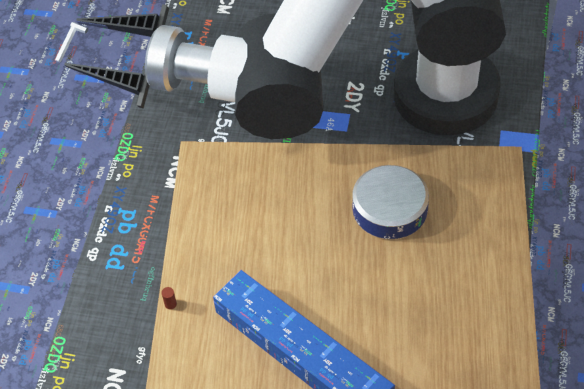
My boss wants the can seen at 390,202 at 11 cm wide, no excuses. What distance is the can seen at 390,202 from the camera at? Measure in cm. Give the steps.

Real span ≈ 8.3 cm
Endpoints: (352, 202), (428, 202)
Apparent span = 428 − 352 = 76 px
Focal length ≈ 1120 px
Distance = focal length × real span ÷ apparent span = 1120 × 8.3 ÷ 76 = 122.3 cm
